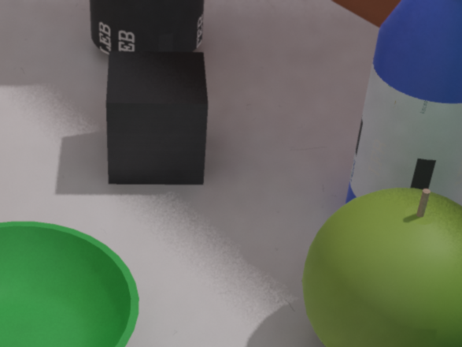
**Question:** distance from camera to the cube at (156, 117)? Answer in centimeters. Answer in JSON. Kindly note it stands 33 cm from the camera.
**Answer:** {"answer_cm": 33}

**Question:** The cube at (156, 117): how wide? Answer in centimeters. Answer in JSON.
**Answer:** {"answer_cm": 3.7}

